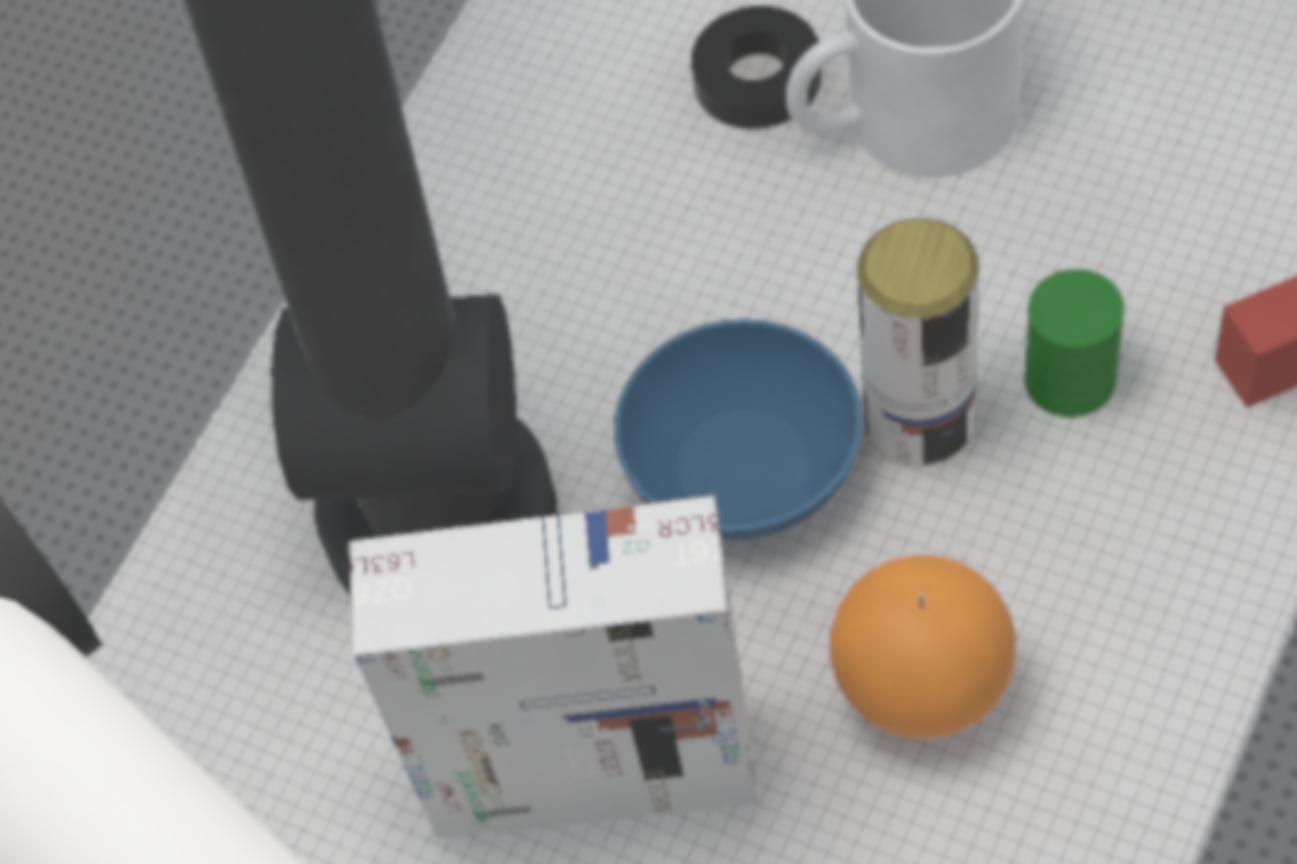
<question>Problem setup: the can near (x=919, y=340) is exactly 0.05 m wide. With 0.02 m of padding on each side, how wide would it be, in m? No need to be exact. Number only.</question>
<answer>0.09</answer>
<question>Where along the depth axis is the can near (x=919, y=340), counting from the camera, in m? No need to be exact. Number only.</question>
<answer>1.08</answer>
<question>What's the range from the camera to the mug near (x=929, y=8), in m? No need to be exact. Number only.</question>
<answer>1.26</answer>
